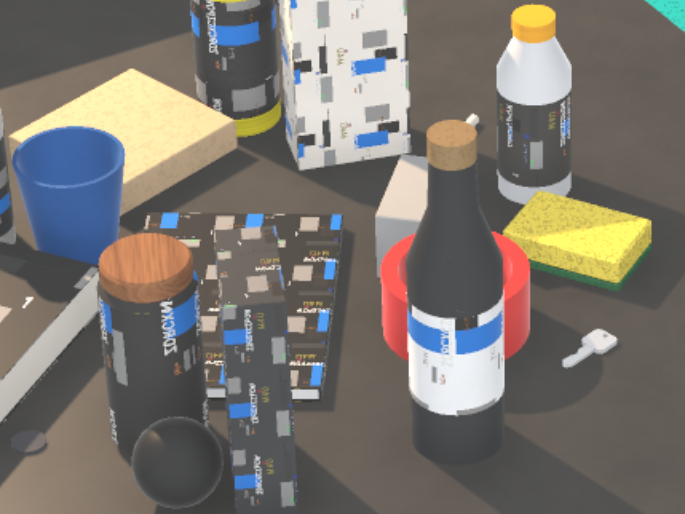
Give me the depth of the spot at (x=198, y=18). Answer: 2.39 m
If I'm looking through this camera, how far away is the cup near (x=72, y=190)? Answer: 2.24 m
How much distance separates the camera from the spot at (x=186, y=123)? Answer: 2.4 m
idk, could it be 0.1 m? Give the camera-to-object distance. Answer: 2.4 m
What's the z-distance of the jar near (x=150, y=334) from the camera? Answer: 2.06 m
